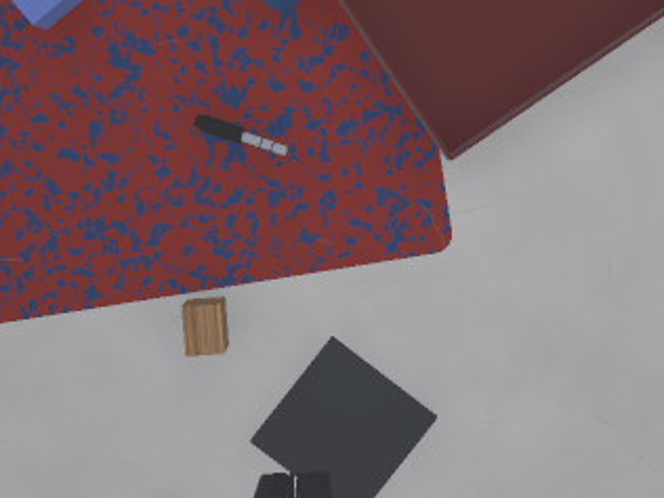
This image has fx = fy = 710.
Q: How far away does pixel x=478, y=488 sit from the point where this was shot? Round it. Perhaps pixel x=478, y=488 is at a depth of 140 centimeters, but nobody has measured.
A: 50 centimeters
